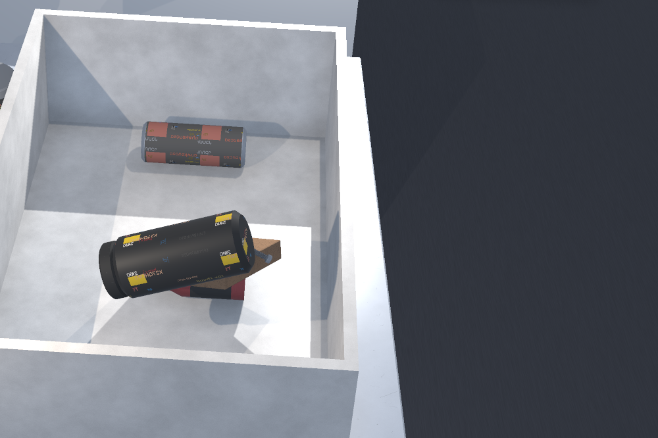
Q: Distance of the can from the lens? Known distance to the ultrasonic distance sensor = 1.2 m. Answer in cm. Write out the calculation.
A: Actual size: about 13.3 cm
Edge pixels: (141, 141), (245, 147)
Apparent size = sqrt((245 - 141)^2 + (147 - 141)^2) = 104 px
Focal length: about 1270 px
Depth = focal length * actual size / apparent size = 1270 * 13.3 / 104 = 162.4 cm
